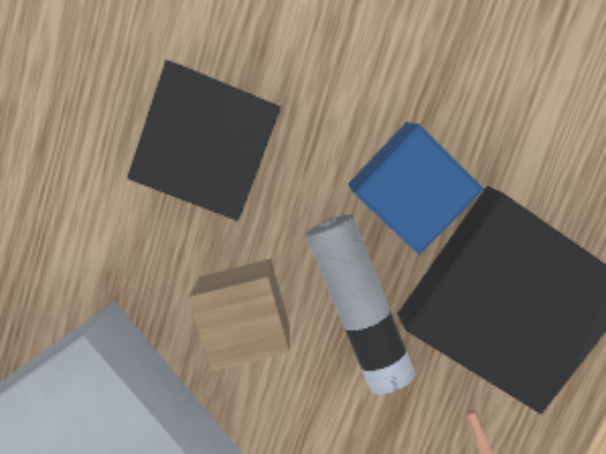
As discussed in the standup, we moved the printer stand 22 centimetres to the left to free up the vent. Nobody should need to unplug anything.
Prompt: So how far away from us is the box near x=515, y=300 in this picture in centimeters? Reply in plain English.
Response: 23.1 centimetres, roughly.

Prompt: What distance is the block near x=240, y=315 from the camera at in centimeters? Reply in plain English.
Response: I'd say 22.4 centimetres.

